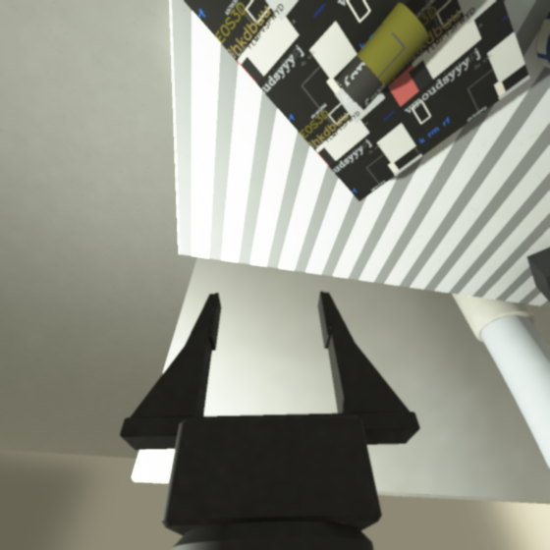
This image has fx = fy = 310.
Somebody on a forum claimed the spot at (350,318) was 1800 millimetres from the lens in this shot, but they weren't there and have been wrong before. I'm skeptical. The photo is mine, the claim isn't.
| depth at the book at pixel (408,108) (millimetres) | 274 |
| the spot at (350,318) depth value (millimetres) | 662 |
